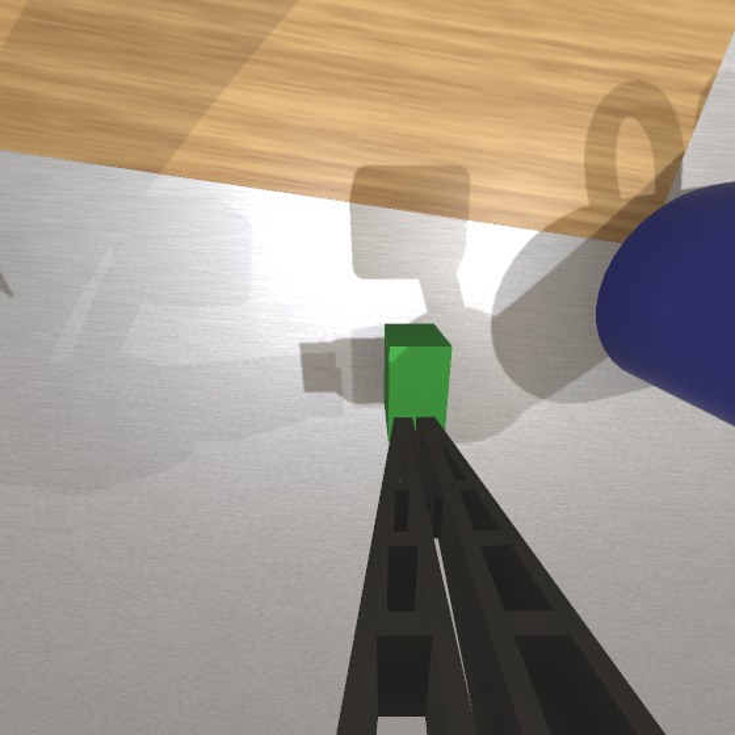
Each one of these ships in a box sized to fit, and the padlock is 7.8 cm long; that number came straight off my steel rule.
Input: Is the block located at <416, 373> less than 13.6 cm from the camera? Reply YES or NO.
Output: YES
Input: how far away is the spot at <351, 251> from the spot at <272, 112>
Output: 5.3 cm
